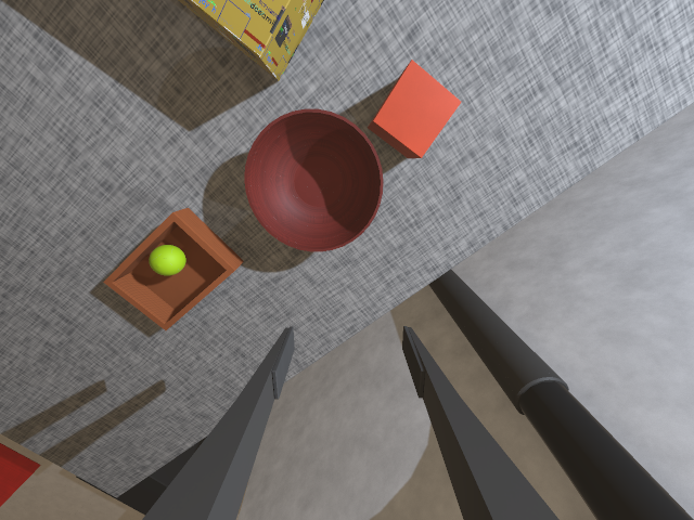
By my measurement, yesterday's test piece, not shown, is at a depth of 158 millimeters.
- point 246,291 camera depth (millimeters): 395
